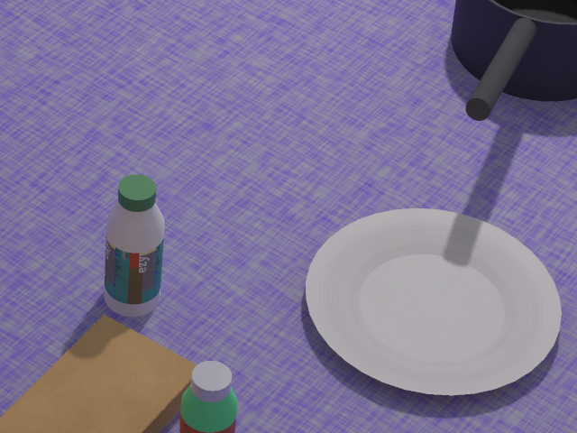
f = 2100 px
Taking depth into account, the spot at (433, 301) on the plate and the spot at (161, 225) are 0.25 m apart.
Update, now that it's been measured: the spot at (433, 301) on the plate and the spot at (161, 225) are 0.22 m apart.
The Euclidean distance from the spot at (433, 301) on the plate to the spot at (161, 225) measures 0.22 m.
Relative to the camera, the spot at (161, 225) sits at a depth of 1.5 m.
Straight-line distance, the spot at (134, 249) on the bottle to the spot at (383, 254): 0.21 m.
